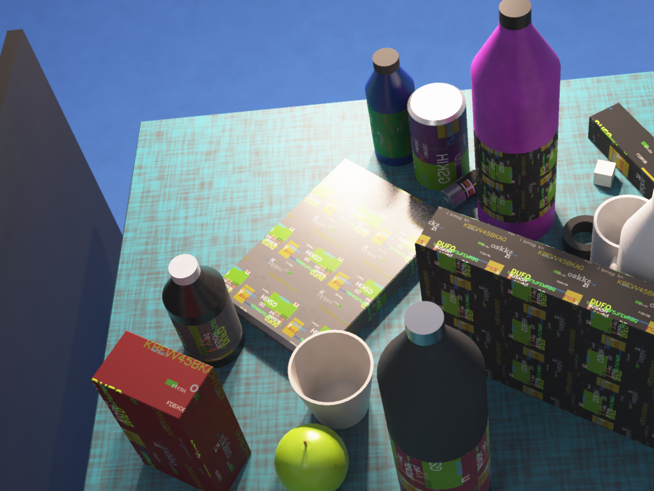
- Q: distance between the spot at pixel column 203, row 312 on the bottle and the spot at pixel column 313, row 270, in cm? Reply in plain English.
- It comes to 16.1 cm.
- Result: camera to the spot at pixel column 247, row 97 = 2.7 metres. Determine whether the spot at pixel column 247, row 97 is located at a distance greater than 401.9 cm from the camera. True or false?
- false
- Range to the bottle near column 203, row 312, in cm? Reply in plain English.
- It's 109.4 cm away.
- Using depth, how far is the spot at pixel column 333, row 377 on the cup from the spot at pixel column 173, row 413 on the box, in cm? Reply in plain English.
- It comes to 24.1 cm.
